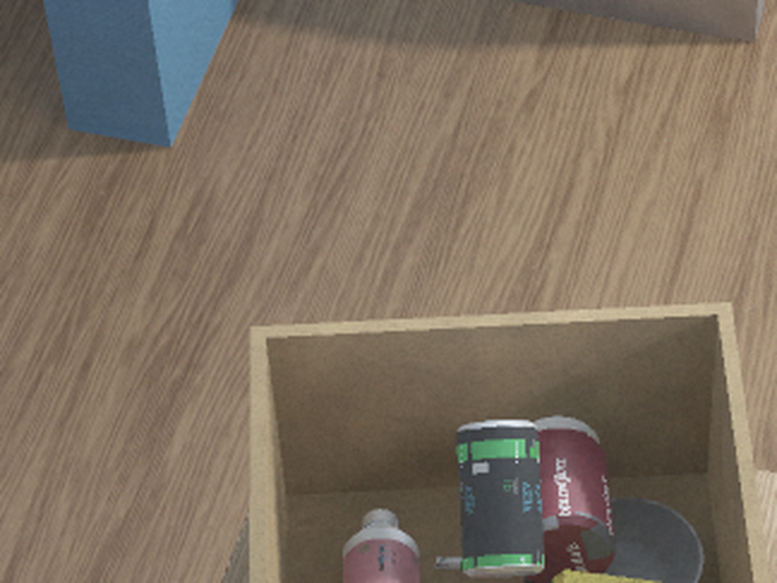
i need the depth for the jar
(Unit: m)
2.31 meters.
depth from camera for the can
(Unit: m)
2.24 meters.
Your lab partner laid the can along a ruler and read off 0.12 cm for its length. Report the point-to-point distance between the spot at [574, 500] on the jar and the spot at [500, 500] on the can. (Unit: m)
0.09 meters.
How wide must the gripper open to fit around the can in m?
0.06 meters.
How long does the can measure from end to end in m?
About 0.12 meters, going by the photo. Is 0.12 cm a typo?
